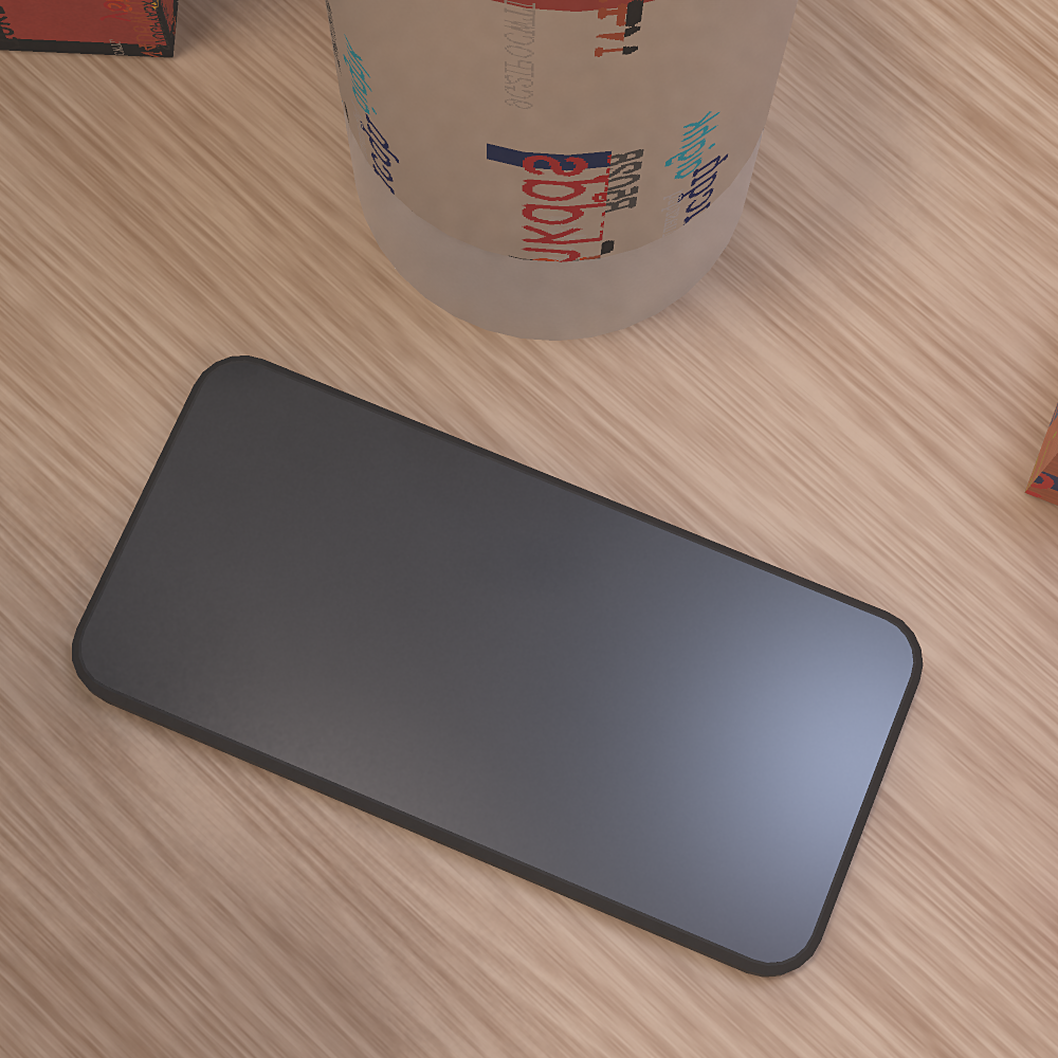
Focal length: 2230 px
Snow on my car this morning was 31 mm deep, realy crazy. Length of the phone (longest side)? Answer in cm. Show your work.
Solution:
Depth ≈ 39.3 cm
Opposite edges: (134, 508), (869, 814)
Size in pixels = √((869 − 134)² + (814 − 508)²) = 796 px
Physical size = depth × size in pixels / focal length = 39.3 × 796 / 2230 = 14.0 cm
